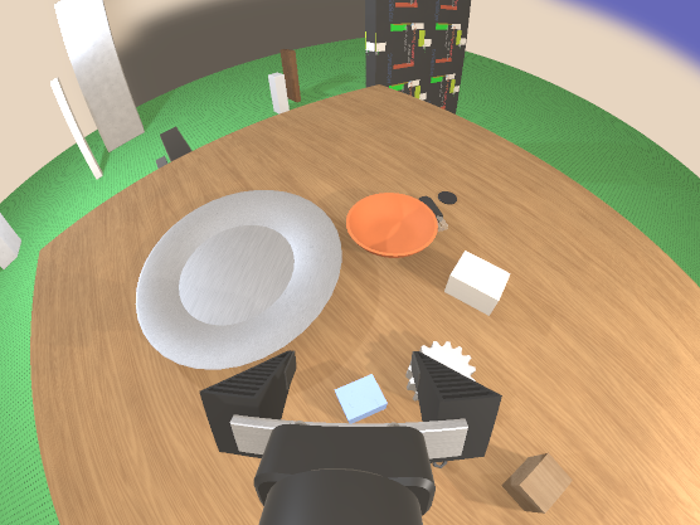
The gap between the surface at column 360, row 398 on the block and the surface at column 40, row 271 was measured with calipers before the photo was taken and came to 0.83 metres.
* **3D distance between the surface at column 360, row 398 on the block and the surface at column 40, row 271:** 0.83 metres
